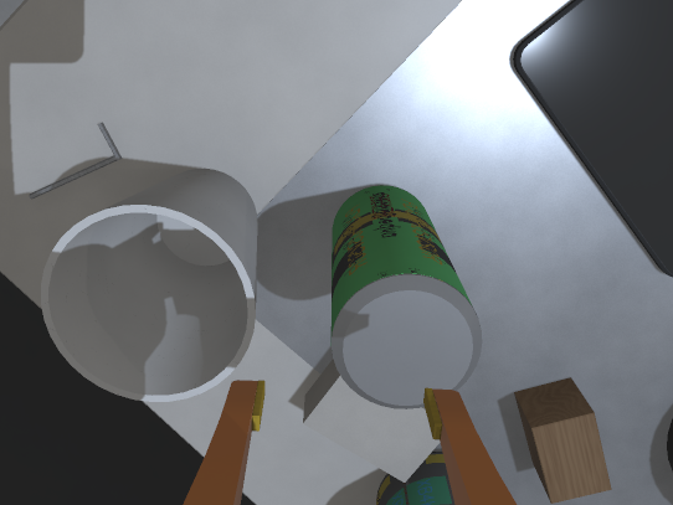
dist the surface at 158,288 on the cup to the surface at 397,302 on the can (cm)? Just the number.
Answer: 14.8
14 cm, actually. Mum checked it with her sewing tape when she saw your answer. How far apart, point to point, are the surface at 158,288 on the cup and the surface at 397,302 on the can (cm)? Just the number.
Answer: 14
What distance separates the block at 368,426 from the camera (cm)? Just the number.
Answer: 34
